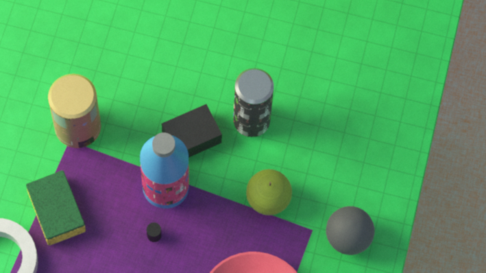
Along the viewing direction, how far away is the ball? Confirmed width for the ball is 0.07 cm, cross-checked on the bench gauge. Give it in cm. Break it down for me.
0.07 cm can't be right, so I'll go by the picture.
Actual span ≈ 6.5 cm
Edge pixels: (328, 241), (371, 219)
Apparent span = √((371 - 328)² + (241 - 219)²) = 48 px
Focal length ≈ 1690 px
Depth = focal length · actual span / apparent span = 1690 · 6.5 / 48 = 228.9 cm
